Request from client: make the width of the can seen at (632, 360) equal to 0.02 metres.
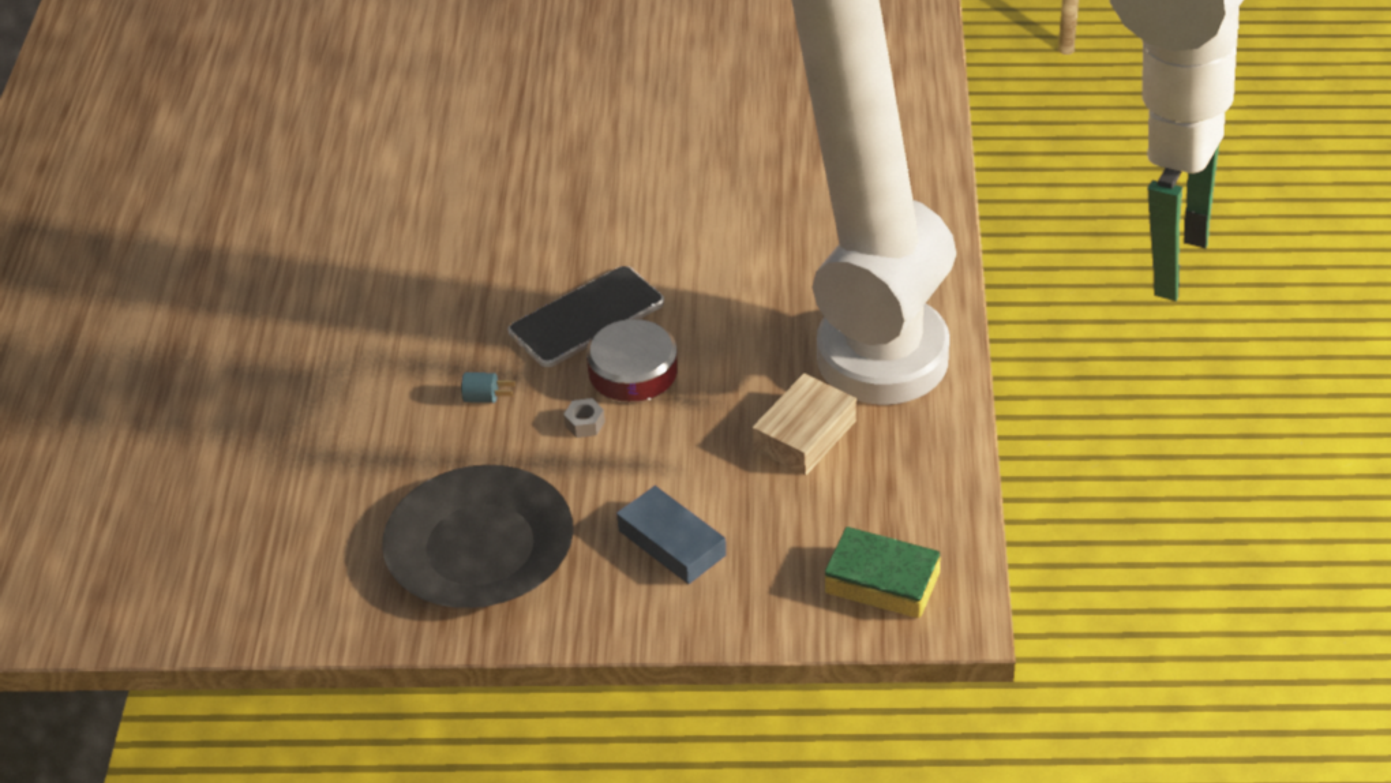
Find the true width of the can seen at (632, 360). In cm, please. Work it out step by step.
Depth ≈ 213.4 cm
Opposite edges: (587, 360), (677, 360)
Span in the image = 677 - 587 = 90 px
Focal length ≈ 2280 px
Actual span = depth × span in the image / focal length = 213.4 × 90 / 2280 = 8.4 cm
